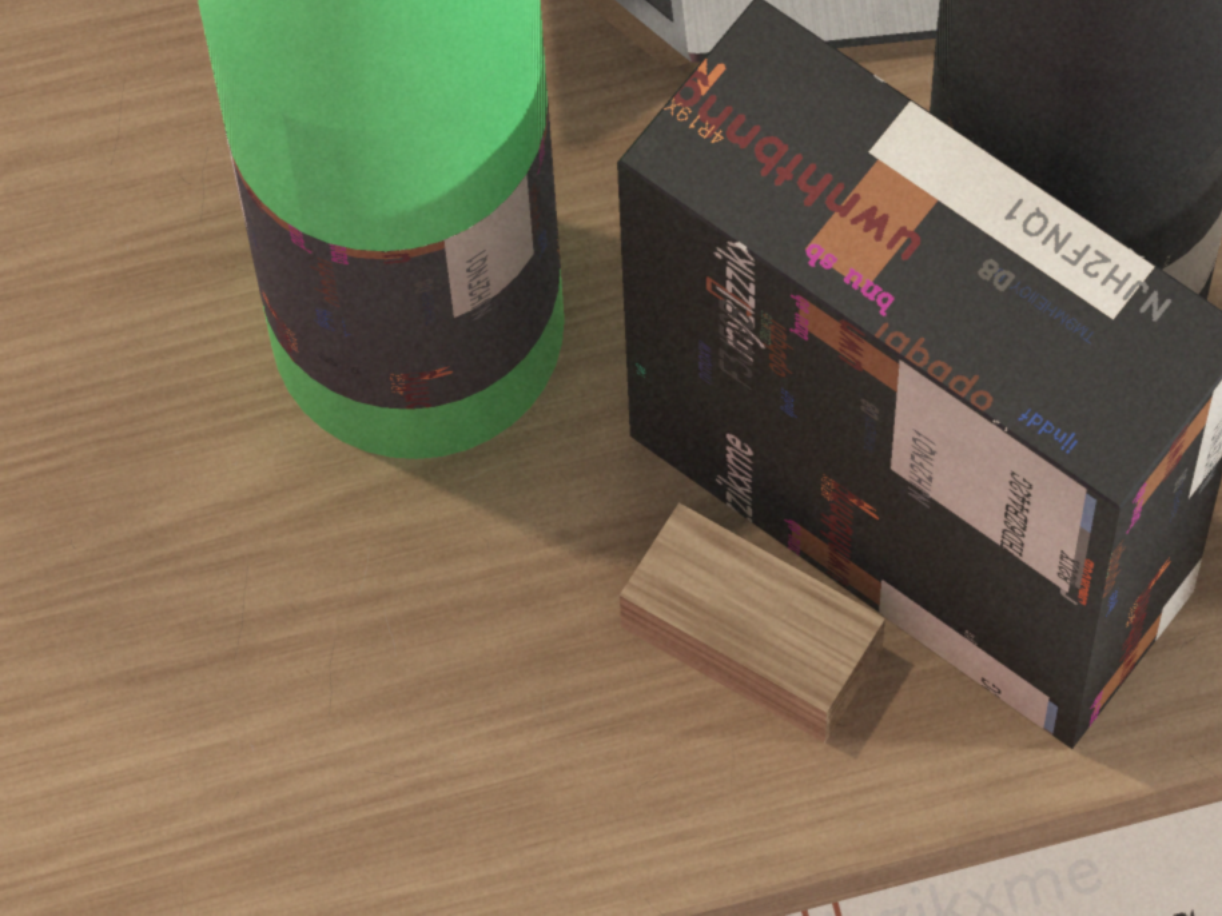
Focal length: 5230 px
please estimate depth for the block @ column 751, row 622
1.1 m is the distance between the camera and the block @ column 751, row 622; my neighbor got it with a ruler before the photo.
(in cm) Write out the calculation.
Depth ≈ 110.0 cm, as given
So the depth is 110.0 cm.
